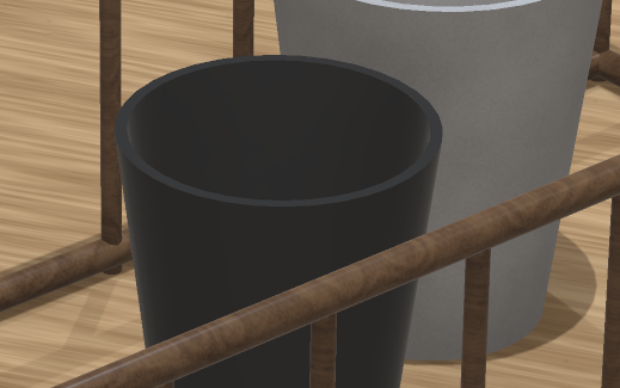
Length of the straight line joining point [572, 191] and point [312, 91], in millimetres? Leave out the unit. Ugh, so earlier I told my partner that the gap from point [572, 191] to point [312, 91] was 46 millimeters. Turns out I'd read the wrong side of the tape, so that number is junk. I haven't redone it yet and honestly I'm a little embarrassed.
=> 109
